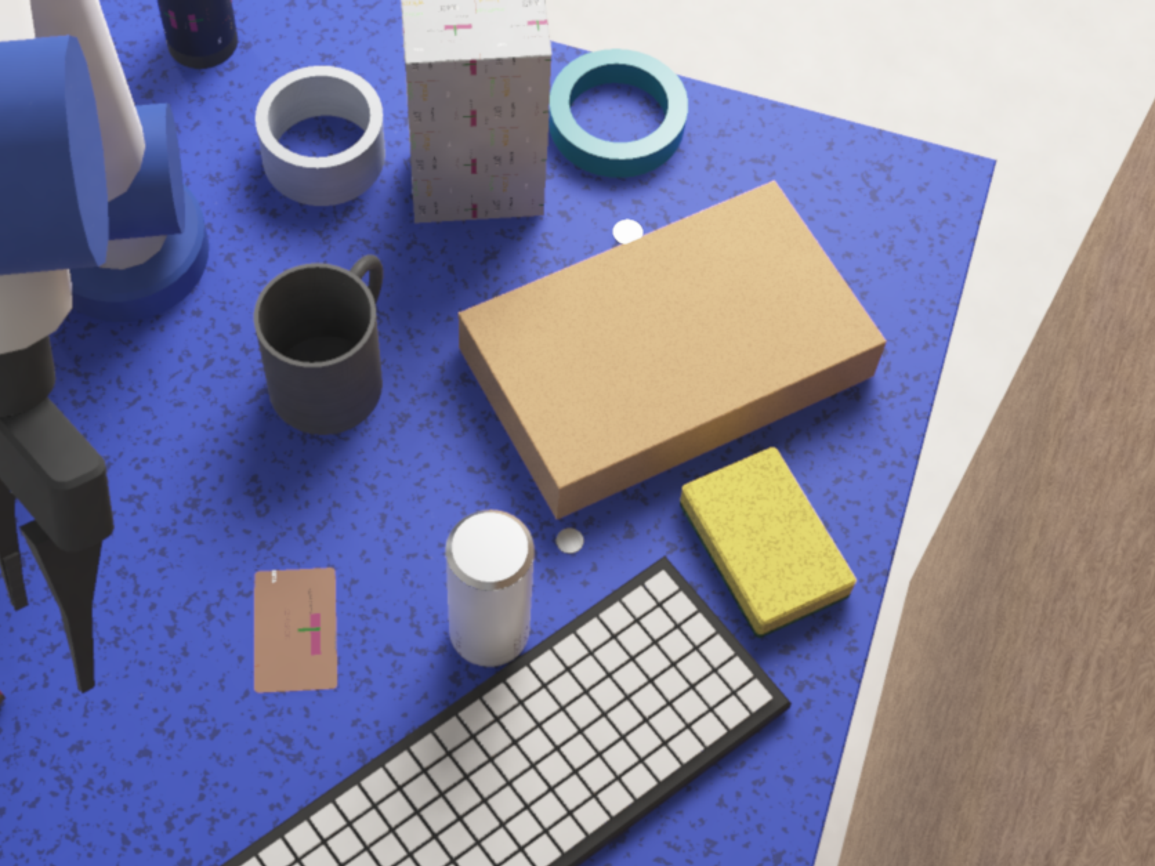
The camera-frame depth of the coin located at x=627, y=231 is 4.5ft.
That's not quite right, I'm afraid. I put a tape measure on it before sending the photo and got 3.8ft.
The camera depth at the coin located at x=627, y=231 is 3.8ft.
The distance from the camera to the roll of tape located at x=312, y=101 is 3.9ft.
